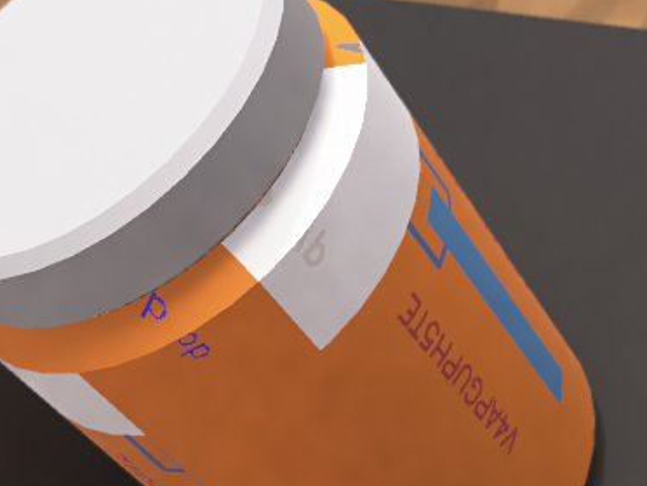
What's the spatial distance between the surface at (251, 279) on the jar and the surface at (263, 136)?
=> around 0.019m
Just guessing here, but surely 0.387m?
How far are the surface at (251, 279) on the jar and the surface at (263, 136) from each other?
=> around 0.019m
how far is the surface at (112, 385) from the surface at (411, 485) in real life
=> around 0.052m
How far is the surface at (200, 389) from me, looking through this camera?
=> around 0.196m
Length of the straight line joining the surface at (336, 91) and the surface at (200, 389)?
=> around 0.044m
